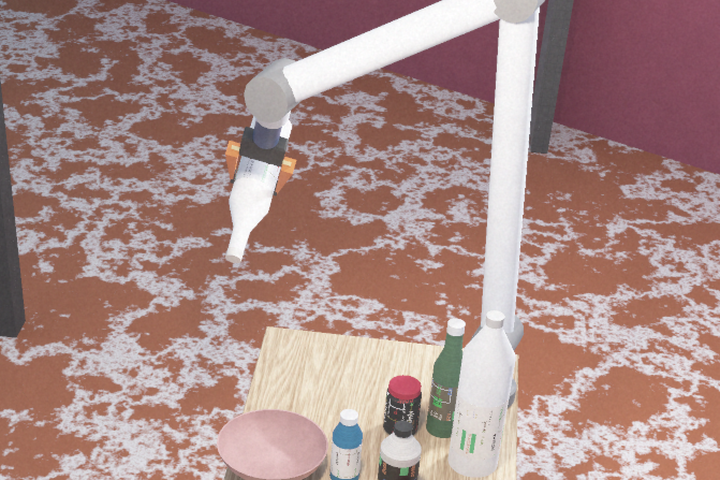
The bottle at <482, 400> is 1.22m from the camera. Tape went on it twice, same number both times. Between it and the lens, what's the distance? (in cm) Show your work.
Depth = 122.0 cm, as given
So the depth is 122.0 cm.
